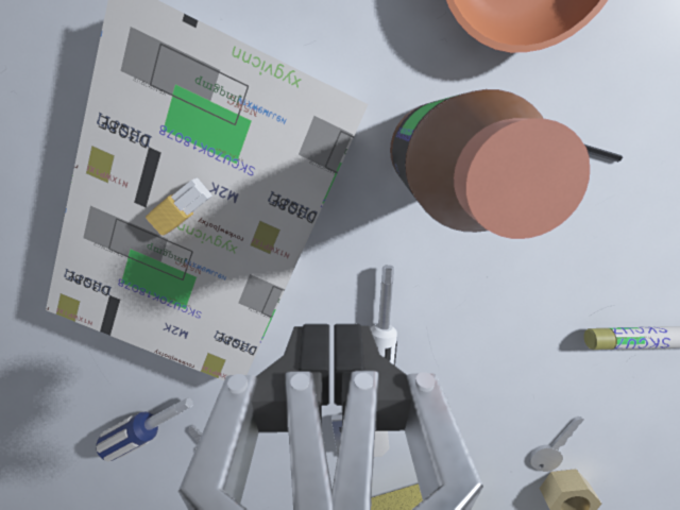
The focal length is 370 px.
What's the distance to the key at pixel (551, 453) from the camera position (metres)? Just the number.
0.277
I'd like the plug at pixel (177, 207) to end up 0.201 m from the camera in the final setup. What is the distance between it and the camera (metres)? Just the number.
0.188
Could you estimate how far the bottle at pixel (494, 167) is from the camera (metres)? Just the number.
0.093
